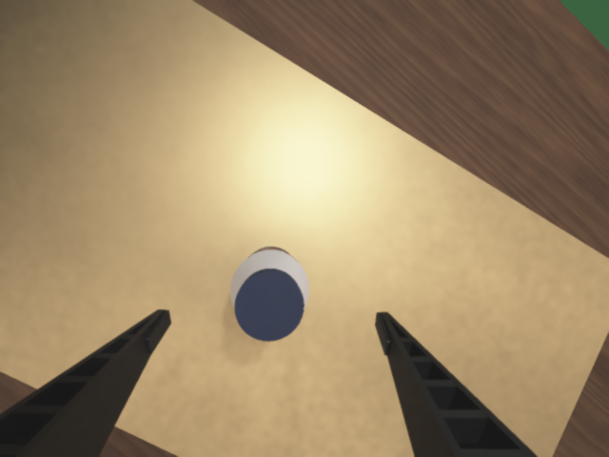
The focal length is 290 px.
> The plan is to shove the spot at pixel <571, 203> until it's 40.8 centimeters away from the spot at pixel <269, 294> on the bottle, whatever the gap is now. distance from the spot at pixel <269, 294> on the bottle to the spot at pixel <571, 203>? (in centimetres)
About 32.4 cm, straight-line.
